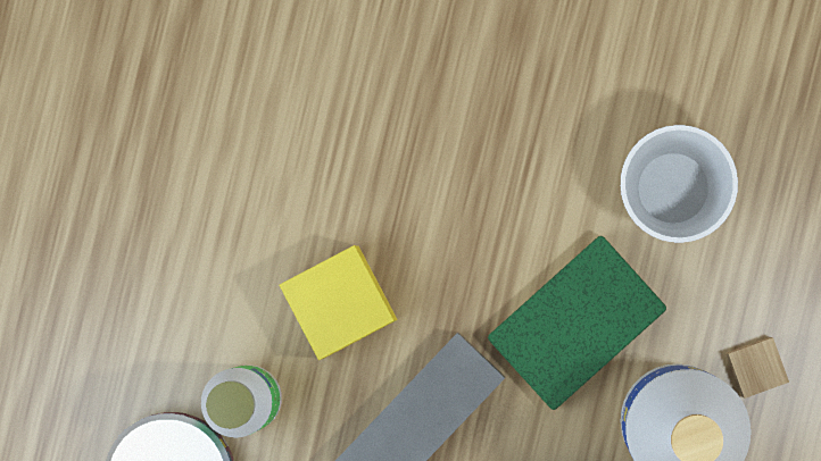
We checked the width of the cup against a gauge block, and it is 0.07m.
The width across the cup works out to 0.07m.
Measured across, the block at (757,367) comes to 0.03m.
